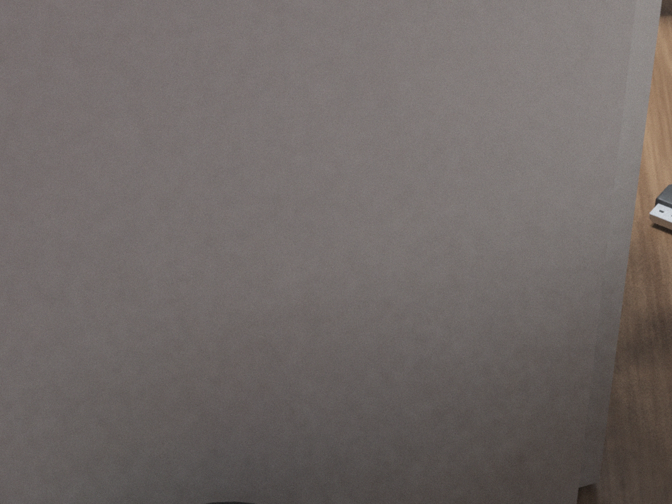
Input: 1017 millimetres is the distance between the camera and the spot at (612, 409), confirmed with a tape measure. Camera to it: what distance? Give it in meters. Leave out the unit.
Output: 1.017
